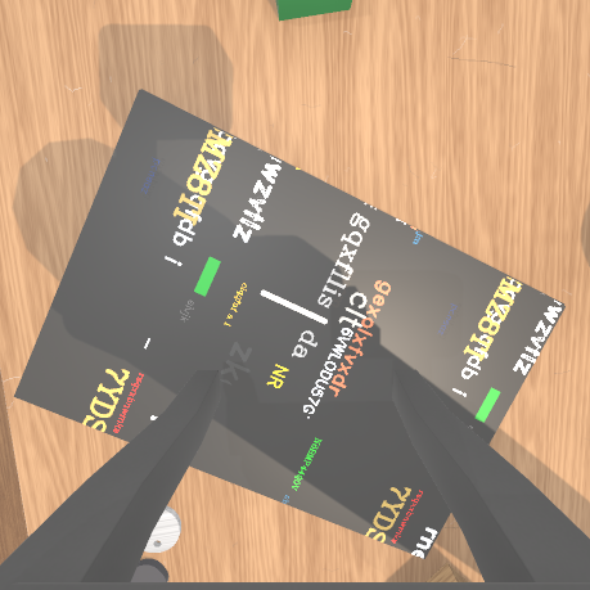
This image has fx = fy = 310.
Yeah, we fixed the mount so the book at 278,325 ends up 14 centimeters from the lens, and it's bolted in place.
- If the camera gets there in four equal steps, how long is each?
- 3.5 centimeters
